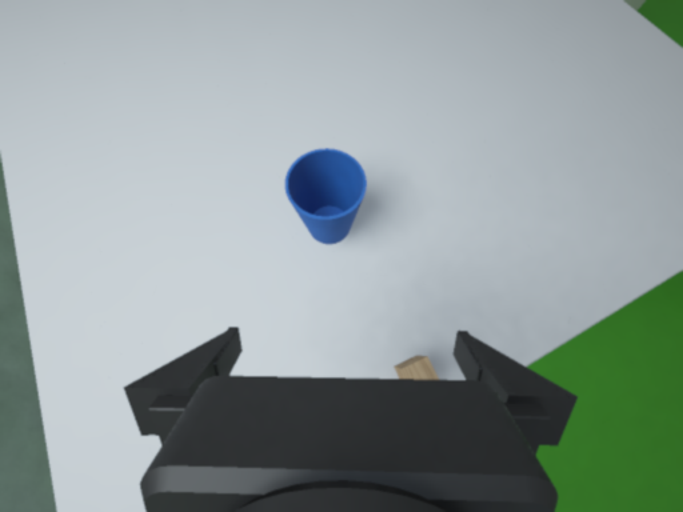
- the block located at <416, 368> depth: 26.1 centimeters.
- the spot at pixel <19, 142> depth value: 38.9 centimeters.
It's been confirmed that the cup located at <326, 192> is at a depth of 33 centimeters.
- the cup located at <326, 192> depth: 33 centimeters.
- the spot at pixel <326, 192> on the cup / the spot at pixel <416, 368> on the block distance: 21.4 centimeters.
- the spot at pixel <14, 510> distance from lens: 34.8 centimeters.
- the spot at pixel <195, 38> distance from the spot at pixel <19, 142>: 29.9 centimeters.
